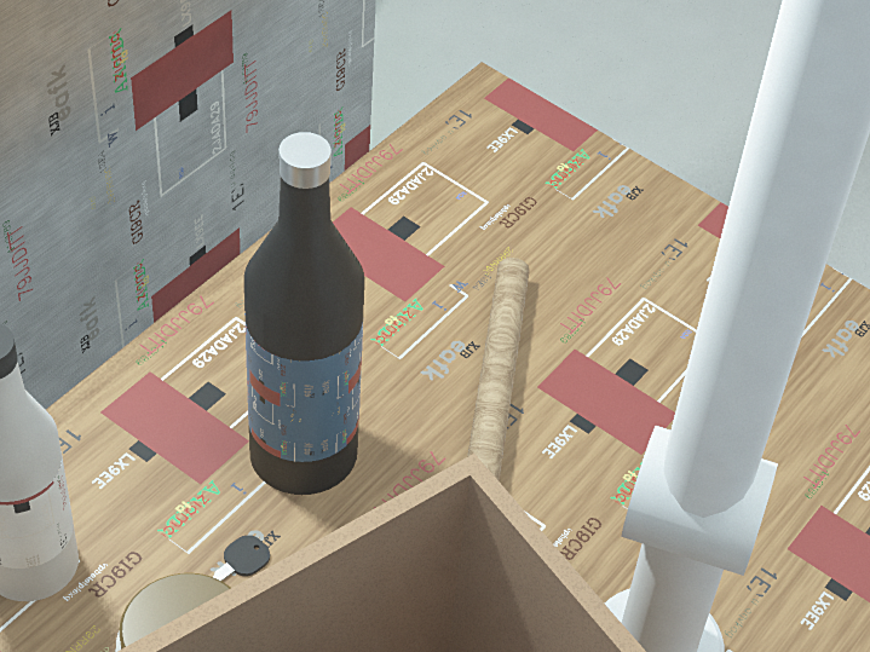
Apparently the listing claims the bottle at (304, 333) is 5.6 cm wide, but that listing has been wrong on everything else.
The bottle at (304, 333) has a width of 7.3 cm.
